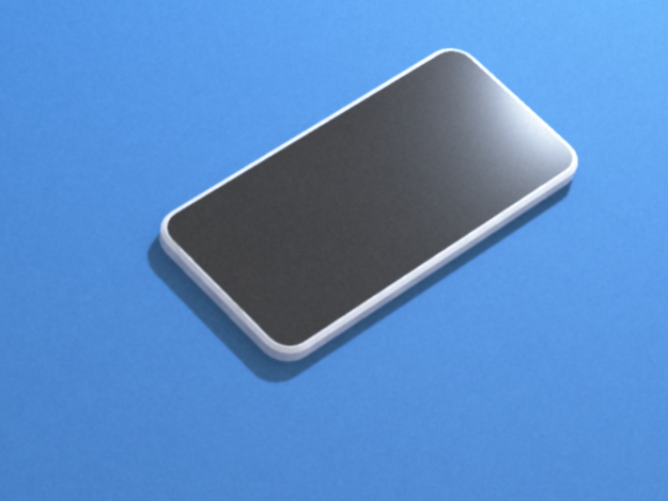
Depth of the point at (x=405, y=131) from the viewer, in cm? about 105.2 cm
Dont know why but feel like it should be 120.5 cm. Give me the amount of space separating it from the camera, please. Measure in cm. about 105.2 cm
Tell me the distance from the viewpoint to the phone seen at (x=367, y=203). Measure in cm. about 102.9 cm
